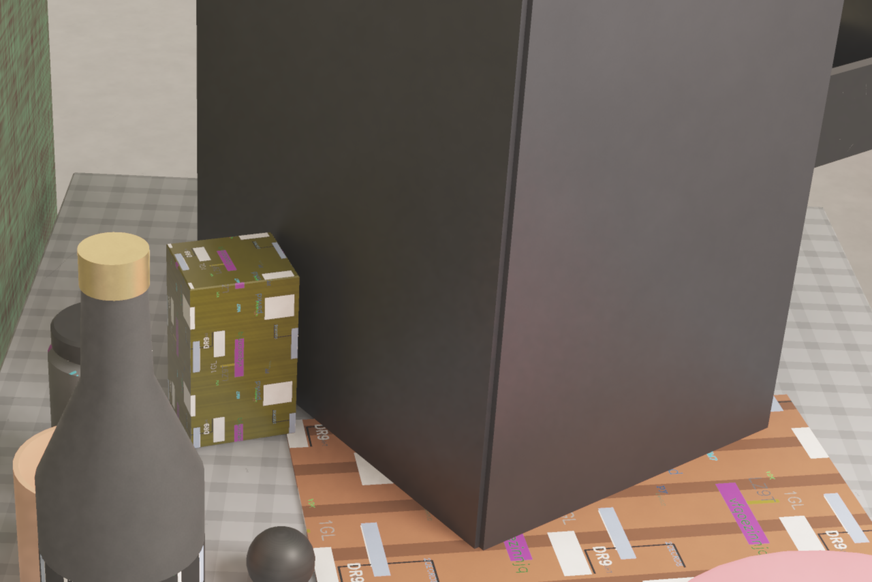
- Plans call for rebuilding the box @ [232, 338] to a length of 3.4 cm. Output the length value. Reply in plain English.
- Probably 13.3 cm.
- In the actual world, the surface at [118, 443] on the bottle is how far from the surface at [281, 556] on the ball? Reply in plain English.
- It comes to 25.6 cm.
